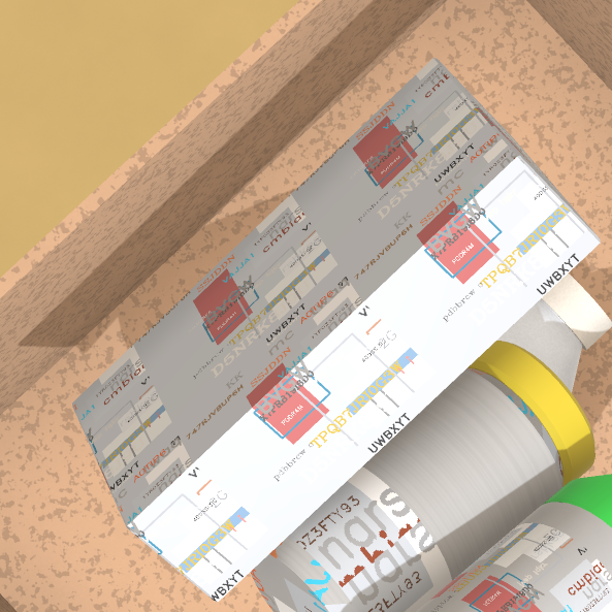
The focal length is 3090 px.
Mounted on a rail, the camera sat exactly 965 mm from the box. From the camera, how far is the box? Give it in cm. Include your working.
Distance from the camera ≈ 96.5 cm (given)
No estimate is needed, so the answer is 96.5 cm.
